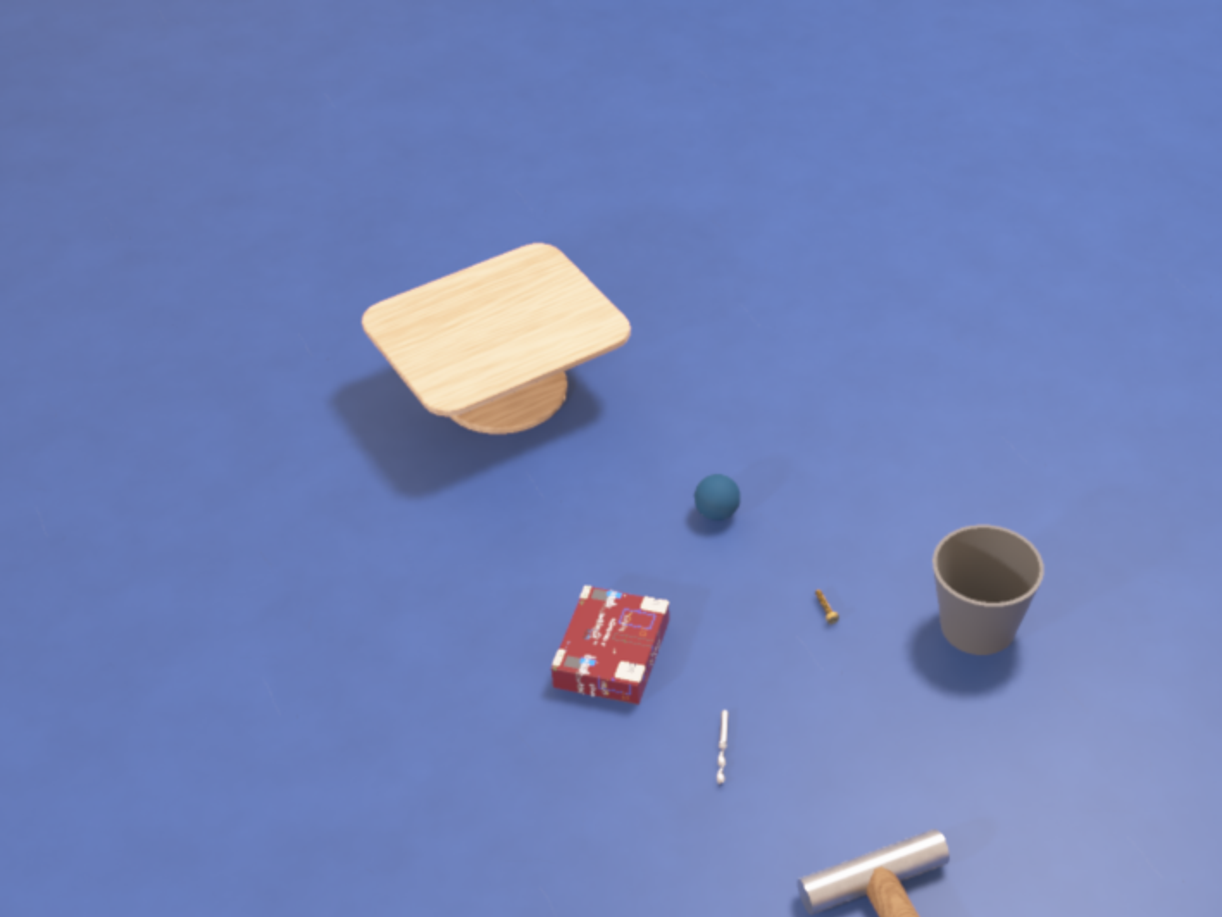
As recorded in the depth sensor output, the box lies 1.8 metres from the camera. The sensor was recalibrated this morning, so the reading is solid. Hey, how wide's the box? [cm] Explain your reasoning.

Distance from the camera = 180.0 cm (from the question)
Edges: (567, 628), (653, 659)
Apparent size = √((653 − 567)² + (659 − 628)²) = 91 px
Focal length ≈ 1740 px
True size = distance from the camera × apparent size ÷ focal length = 180.0 × 91 ÷ 1740 = 9.4 cm
